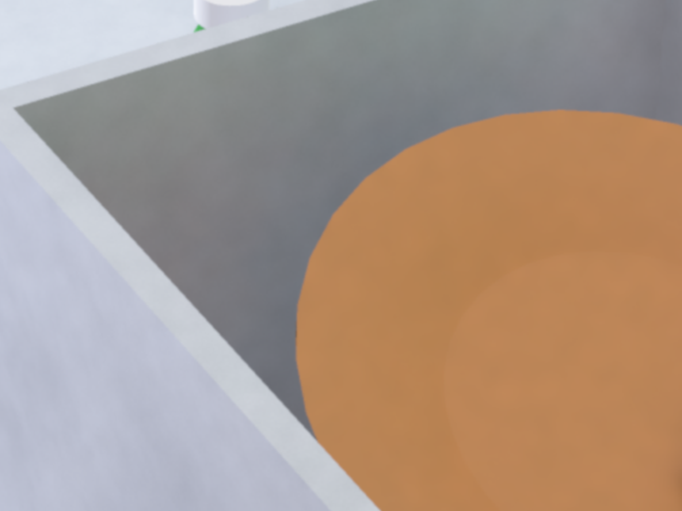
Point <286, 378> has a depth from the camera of 1240 millimeters.
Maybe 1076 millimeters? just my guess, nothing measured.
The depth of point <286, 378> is 1240 millimeters.
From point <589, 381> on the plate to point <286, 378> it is 203 millimeters.
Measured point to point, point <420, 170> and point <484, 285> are 46 millimeters apart.
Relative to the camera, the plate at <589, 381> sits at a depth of 1064 millimeters.
